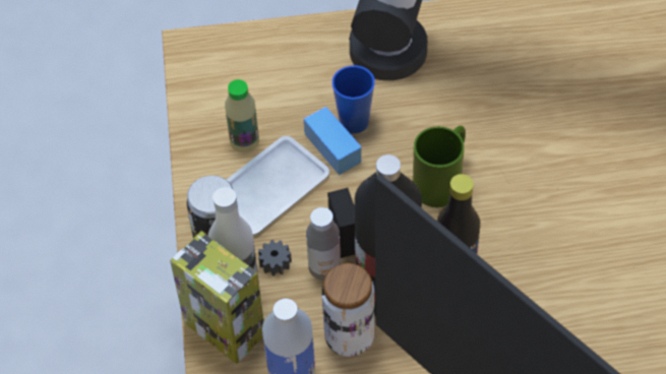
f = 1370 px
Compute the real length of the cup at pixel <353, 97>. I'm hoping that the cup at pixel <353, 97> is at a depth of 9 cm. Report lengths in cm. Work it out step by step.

Distance from the camera ≈ 210.7 cm
Edges: (350, 66), (362, 130)
Size in the image = √((362 − 350)² + (130 − 66)²) = 65 px
True size = distance from the camera × size in the image ÷ focal length = 210.7 × 65 ÷ 1370 = 10.0 cm
